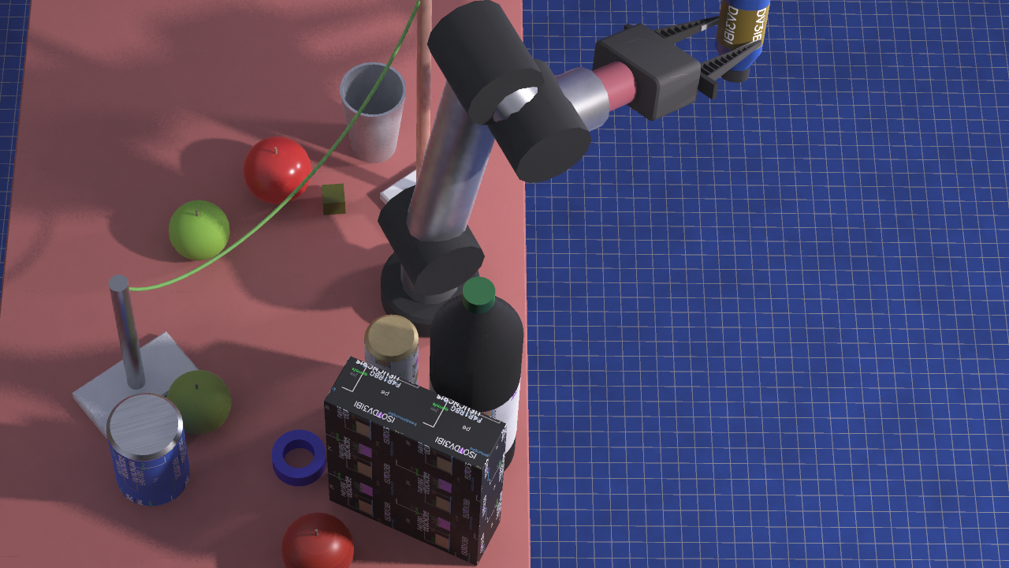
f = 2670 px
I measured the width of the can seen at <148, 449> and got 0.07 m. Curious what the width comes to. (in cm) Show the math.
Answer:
Physical span = 7.0 cm (your figure)
So the width is 7.0 cm.
